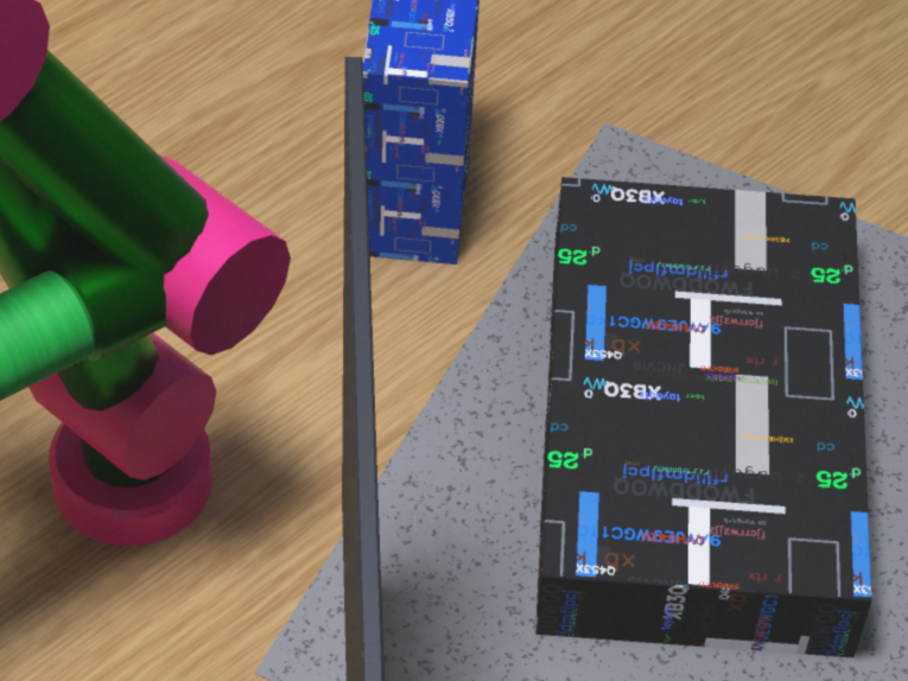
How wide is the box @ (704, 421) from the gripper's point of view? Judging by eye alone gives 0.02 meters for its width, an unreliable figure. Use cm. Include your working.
Depth ≈ 151.0 cm
Edges: (546, 409), (863, 425)
Size in the image = √((863 − 546)² + (425 − 409)²) = 317 px
Focal length ≈ 2550 px
True size = depth × size in the image / focal length = 151.0 × 317 / 2550 = 18.8 cm
